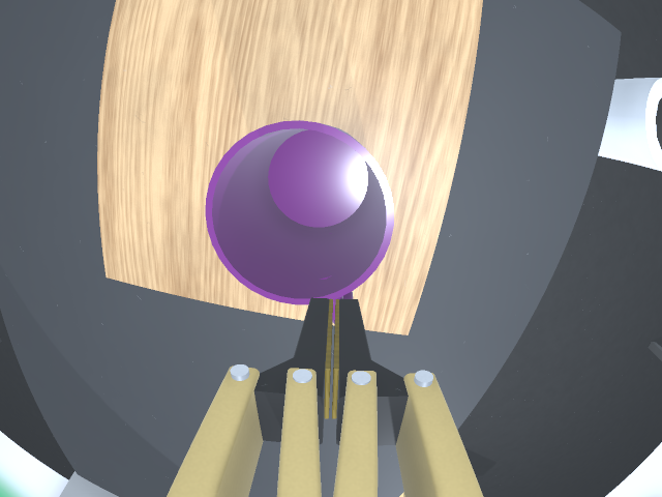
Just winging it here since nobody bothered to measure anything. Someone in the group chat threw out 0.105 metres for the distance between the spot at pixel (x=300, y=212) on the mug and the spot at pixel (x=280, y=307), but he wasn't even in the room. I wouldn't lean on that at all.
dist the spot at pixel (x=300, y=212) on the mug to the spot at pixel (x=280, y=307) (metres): 0.081
